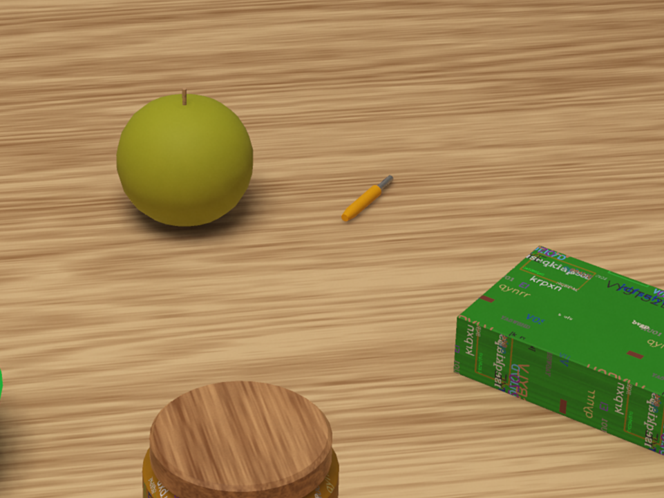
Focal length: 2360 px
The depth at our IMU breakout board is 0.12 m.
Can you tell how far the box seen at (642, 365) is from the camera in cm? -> 120.4
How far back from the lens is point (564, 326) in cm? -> 123.3
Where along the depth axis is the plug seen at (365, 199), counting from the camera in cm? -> 139.5
